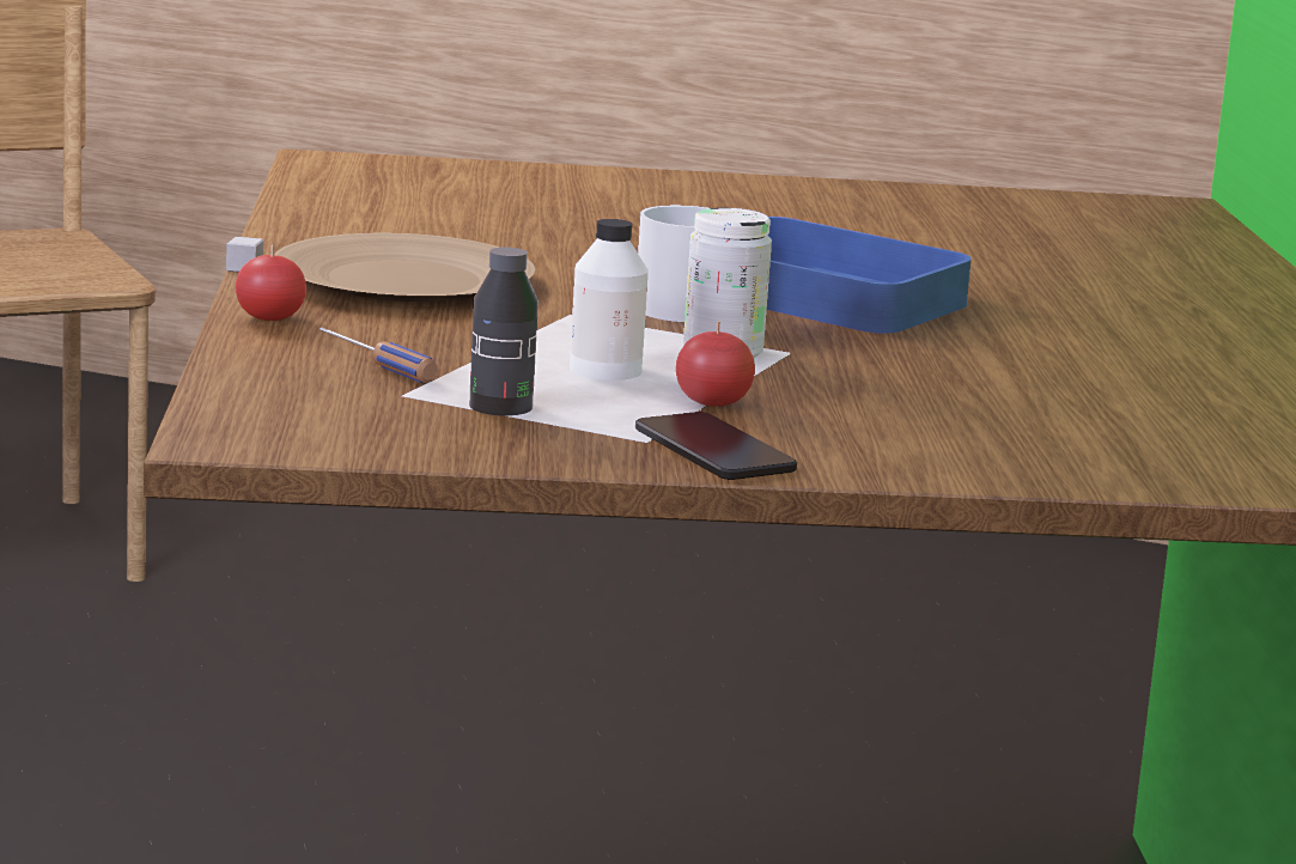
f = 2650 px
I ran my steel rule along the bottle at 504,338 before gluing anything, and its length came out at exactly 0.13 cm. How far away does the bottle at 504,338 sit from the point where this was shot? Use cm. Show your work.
0.13 cm can't be right, so I'll go by the picture.
Physical span ≈ 13.5 cm
Edge pixels: (500, 415), (508, 247)
Span in pixels = √((508 − 500)² + (415 − 247)²) = 168 px
Distance = focal length × physical span / span in pixels = 2650 × 13.5 / 168 = 212.9 cm
